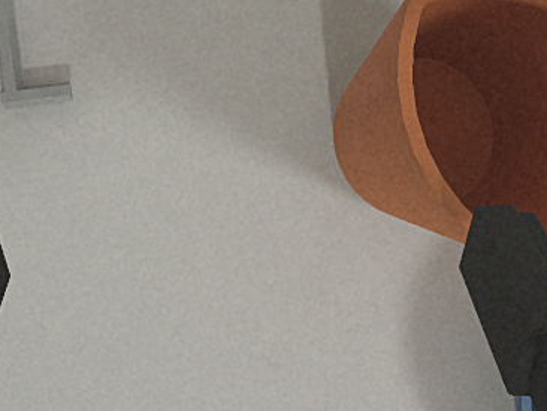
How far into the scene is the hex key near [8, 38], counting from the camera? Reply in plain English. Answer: Roughly 206 millimetres from the viewpoint.
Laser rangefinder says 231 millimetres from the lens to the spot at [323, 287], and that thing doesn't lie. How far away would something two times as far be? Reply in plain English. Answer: Going by the figure you gave, it's 462 millimetres.
